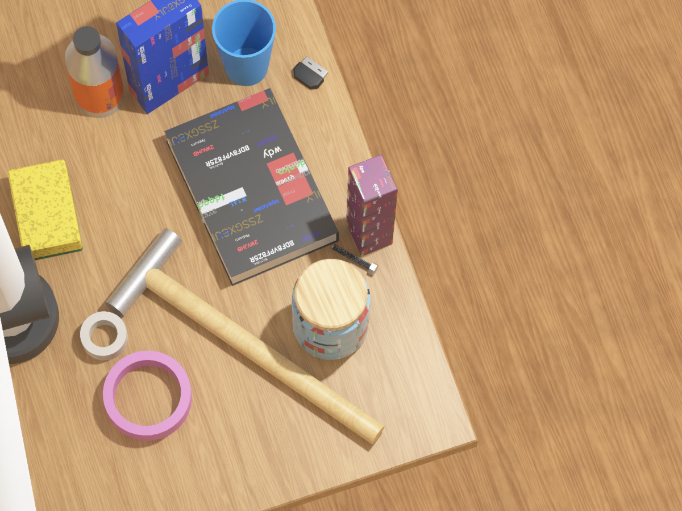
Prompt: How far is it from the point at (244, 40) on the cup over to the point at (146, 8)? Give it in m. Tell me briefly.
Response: That's roughly 0.2 m.

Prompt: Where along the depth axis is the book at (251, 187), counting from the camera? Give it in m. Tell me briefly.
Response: Estimated at 2.59 m.

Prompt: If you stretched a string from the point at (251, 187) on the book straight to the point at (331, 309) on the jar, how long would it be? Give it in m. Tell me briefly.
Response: Around 0.21 m, point to point.

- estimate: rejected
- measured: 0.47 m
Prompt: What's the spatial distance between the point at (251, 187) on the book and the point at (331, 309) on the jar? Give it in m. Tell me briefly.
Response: The answer is 0.47 m.

